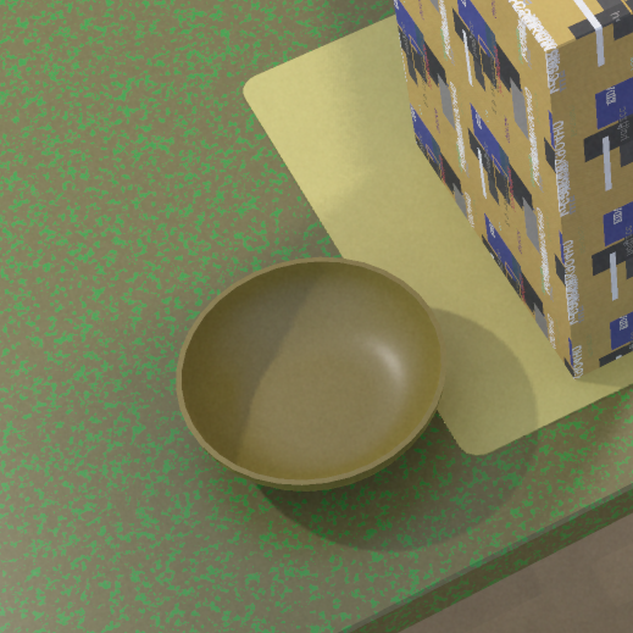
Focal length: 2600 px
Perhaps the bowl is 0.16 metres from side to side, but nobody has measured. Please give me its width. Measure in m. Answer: 0.14 metres.
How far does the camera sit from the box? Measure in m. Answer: 1.23 metres.
